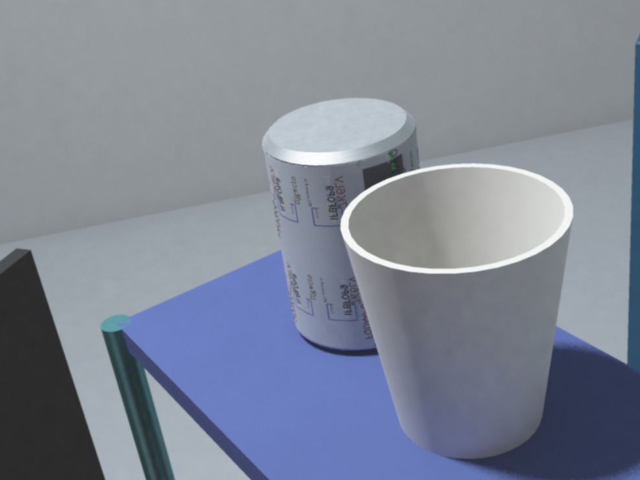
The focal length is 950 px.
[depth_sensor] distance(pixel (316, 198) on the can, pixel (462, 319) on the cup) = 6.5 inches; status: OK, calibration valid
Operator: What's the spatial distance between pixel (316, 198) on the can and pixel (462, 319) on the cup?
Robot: 6.5 inches.
